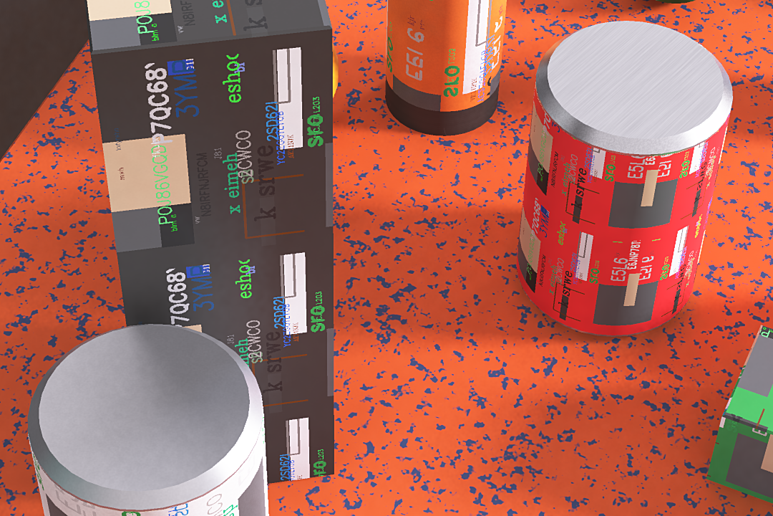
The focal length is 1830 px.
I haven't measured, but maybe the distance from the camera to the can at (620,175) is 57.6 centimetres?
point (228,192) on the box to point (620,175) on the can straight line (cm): 16.8
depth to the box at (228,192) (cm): 57.2
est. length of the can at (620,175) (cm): 12.6
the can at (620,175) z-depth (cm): 67.1
